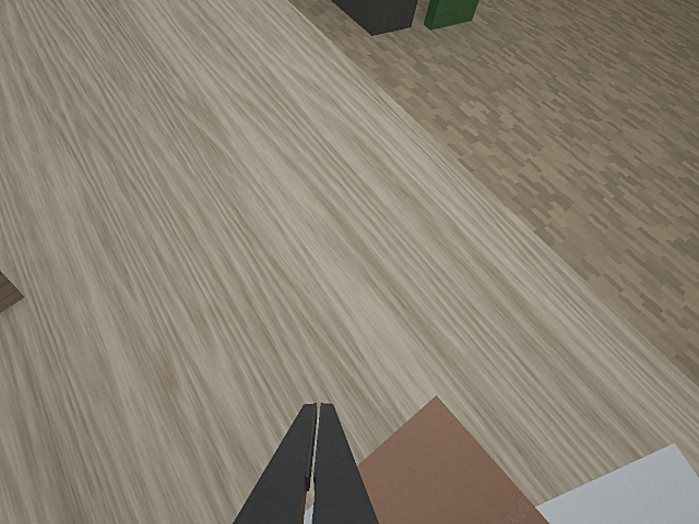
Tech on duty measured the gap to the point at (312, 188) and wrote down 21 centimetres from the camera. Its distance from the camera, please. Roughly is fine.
21 centimetres
